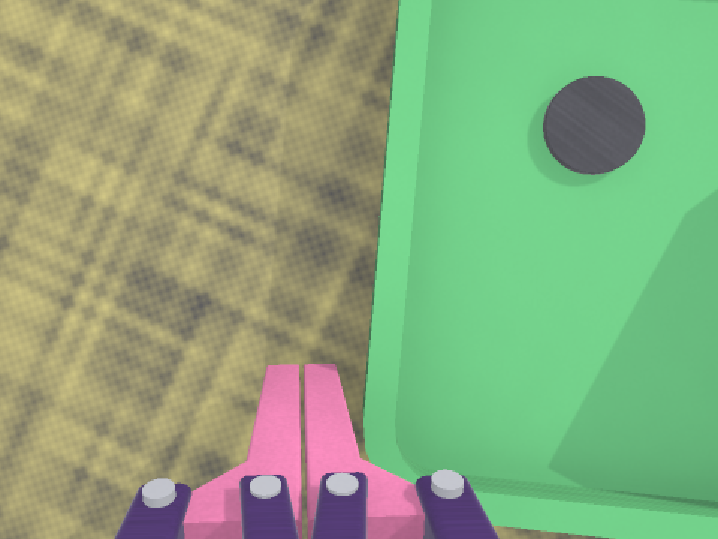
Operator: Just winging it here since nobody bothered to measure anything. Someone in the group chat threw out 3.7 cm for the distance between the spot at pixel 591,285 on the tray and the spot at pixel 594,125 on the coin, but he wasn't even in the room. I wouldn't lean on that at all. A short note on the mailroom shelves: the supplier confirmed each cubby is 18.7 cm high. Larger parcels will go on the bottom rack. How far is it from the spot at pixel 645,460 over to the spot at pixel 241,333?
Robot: 8.8 cm
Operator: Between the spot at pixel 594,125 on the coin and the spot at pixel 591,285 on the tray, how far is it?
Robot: 3.3 cm
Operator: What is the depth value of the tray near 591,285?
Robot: 13.7 cm
